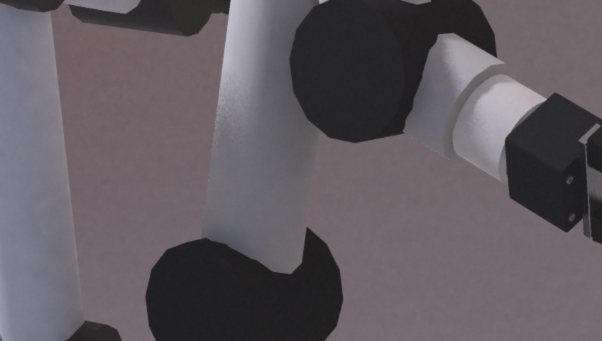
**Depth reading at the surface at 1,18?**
1.67 metres or so.

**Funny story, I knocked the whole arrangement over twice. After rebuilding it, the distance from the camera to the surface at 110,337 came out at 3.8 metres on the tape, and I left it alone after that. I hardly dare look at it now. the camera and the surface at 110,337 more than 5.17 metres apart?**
No.

